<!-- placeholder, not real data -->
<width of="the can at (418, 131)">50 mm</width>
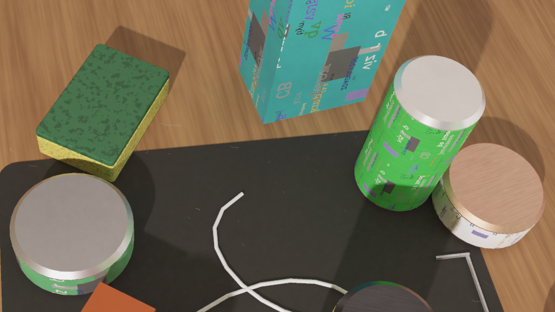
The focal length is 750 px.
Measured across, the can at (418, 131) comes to 63 mm.
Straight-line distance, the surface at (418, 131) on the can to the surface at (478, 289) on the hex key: 146 mm.
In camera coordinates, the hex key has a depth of 577 mm.
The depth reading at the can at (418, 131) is 515 mm.
